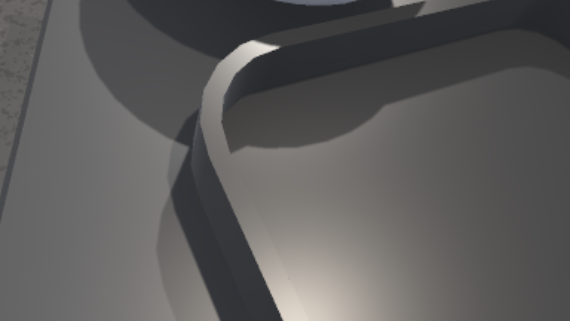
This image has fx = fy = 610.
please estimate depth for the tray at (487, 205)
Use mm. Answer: 190 mm.
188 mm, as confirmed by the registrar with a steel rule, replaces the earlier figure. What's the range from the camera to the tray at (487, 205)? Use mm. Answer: 188 mm.
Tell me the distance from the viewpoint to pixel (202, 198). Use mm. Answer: 167 mm.
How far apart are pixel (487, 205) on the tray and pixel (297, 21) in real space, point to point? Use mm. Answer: 89 mm.
